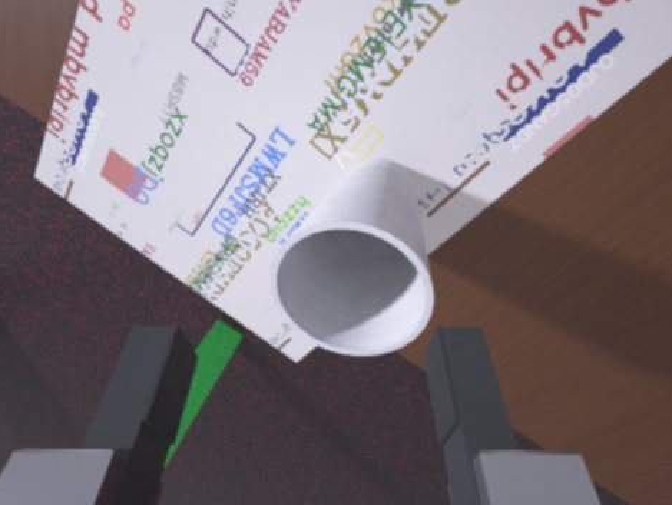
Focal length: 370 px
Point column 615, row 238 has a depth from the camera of 23 centimetres.
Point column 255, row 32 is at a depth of 21 centimetres.
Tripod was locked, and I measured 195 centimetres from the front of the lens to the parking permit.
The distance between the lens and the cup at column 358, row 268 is 21 centimetres.
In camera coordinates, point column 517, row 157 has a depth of 21 centimetres.
